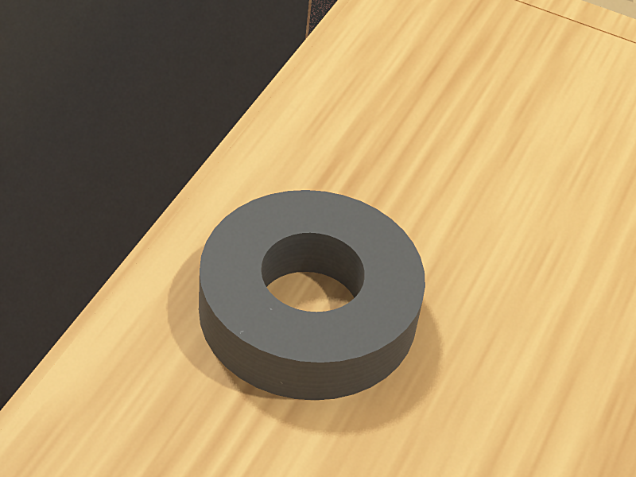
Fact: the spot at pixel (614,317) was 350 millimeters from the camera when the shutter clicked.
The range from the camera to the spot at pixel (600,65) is 422 millimeters.
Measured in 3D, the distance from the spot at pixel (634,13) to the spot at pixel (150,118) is 348 millimeters.
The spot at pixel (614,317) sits 350 millimeters from the camera.
